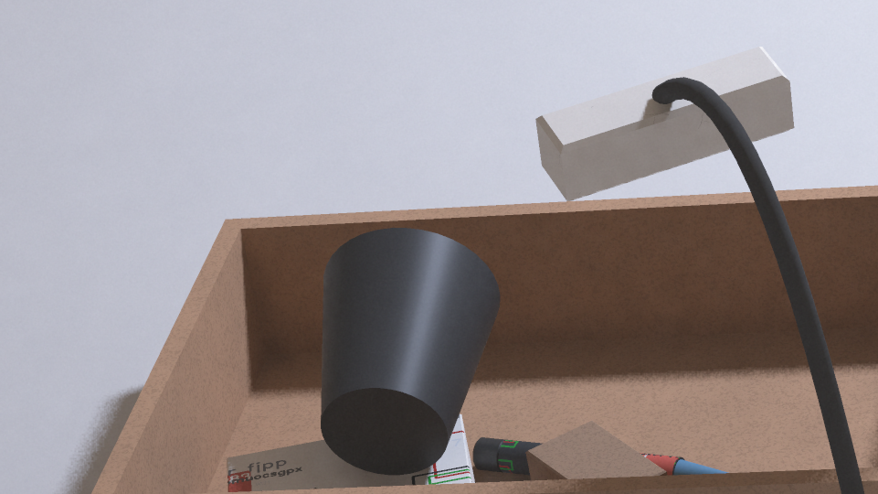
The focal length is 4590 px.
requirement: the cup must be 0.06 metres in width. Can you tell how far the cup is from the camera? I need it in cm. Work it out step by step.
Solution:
True size ≈ 7.3 cm
Edge pixels: (322, 349), (481, 353)
Apparent size = √((481 − 322)² + (353 − 349)²) = 159 px
Depth = focal length × true size ÷ apparent size = 4590 × 7.3 ÷ 159 = 210.7 cm
